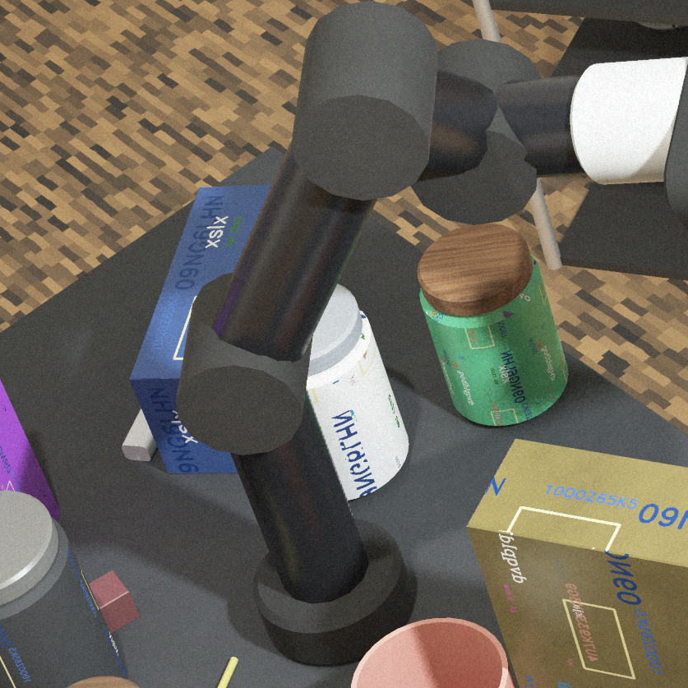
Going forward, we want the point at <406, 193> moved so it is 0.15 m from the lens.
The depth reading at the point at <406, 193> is 3.21 m.
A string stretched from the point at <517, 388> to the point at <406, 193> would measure 1.39 m.
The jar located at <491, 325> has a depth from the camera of 1.8 m.
